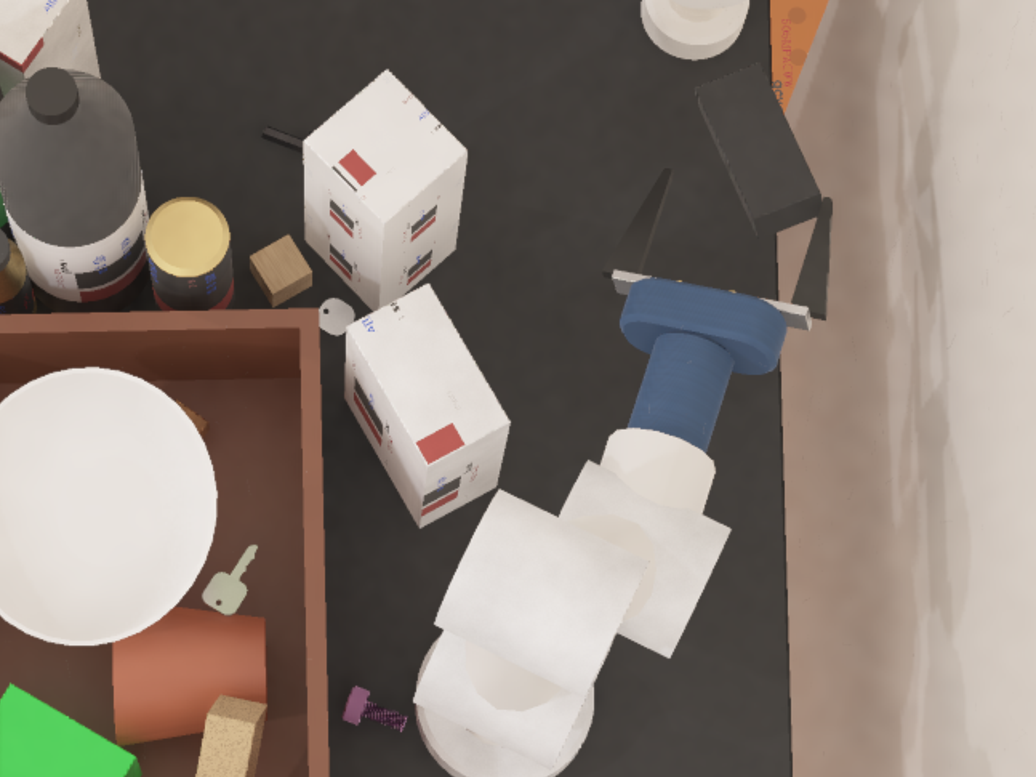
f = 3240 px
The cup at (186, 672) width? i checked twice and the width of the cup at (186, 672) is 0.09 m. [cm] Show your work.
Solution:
Real size = 9.0 cm (from the question)
There's nothing to calculate: the width is 9.0 cm.
